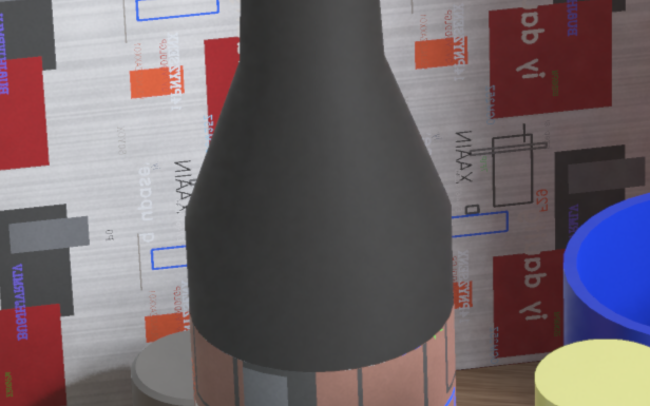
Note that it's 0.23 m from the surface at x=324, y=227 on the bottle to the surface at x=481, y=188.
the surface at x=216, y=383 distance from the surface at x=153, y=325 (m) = 0.2
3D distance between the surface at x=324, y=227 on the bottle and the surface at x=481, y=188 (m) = 0.23
